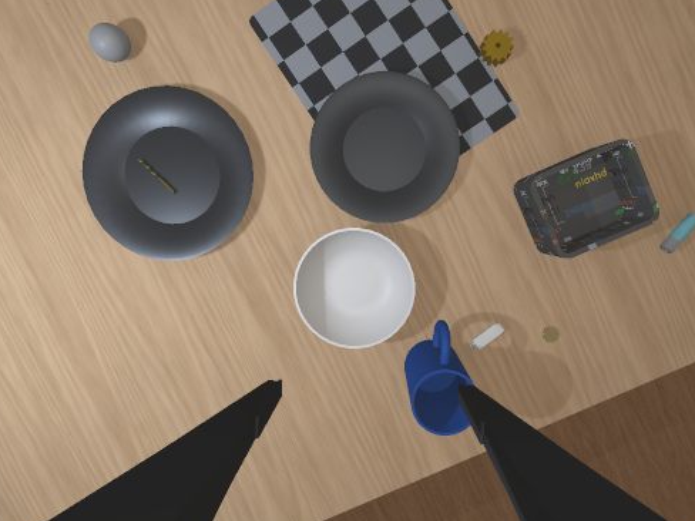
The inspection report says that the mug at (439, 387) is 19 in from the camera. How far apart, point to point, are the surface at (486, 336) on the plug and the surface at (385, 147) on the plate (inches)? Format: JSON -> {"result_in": 10}
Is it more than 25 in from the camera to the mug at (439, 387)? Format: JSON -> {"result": false}
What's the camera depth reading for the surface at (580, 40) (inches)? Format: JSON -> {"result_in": 17}
